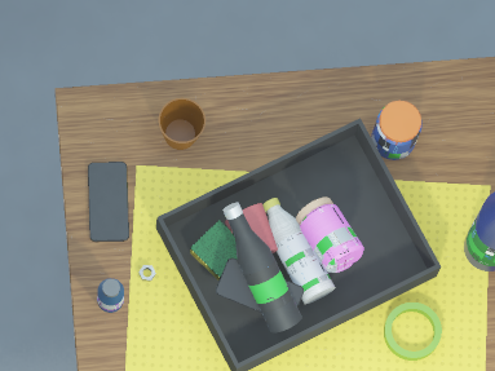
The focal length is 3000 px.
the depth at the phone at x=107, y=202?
It's about 17.3 feet away.

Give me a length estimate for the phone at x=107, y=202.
0.5 feet.

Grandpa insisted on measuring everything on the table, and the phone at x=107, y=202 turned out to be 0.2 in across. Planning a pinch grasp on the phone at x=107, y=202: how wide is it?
0.2 in can't be right. It looks like about 0.2 feet.

